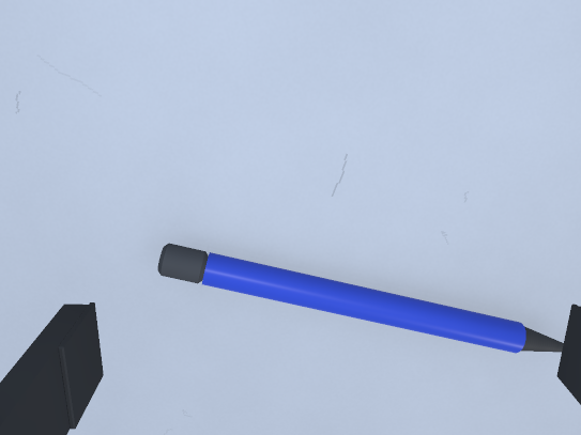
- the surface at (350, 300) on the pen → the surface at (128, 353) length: 6 cm.
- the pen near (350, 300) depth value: 13 cm.
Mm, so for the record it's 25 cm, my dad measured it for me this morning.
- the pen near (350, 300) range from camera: 25 cm.
